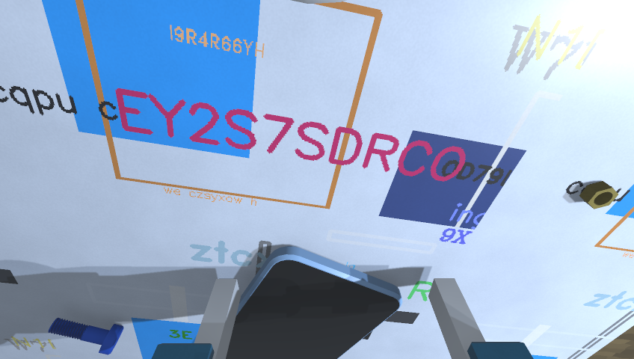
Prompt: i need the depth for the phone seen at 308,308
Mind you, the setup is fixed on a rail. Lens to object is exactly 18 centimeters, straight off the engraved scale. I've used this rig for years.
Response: 18 centimeters

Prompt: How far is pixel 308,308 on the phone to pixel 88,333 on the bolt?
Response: 14 centimeters

